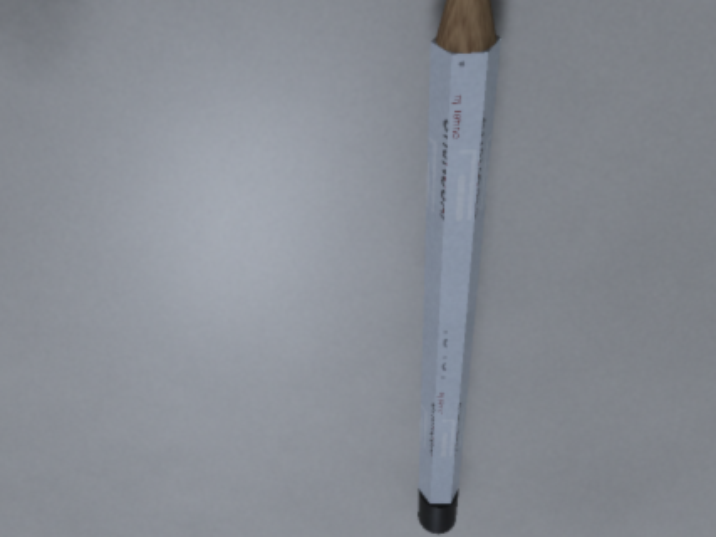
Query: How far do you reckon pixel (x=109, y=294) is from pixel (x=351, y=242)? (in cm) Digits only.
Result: 4.7
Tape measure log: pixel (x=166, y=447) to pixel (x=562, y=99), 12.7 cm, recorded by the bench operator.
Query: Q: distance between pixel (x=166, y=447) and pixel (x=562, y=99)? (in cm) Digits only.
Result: 12.7
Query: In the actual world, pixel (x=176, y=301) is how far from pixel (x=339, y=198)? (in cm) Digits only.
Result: 4.3
